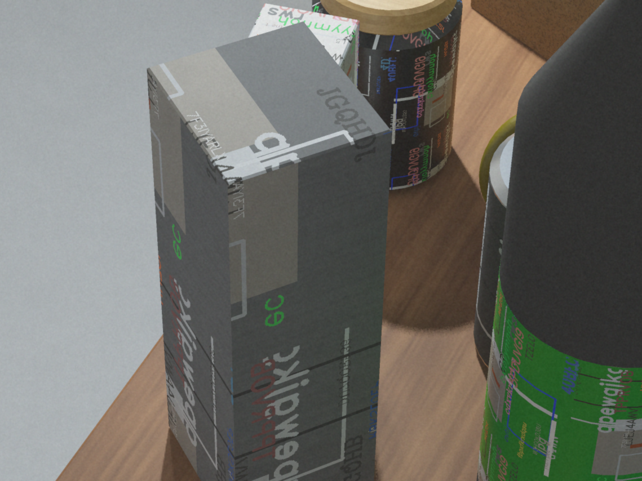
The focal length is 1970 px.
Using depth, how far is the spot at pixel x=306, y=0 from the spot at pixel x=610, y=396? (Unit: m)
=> 1.48 metres
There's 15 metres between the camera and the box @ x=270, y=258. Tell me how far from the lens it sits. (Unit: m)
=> 15 metres can't be right. It looks like about 0.73 metres.
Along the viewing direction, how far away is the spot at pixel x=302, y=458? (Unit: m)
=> 0.82 metres
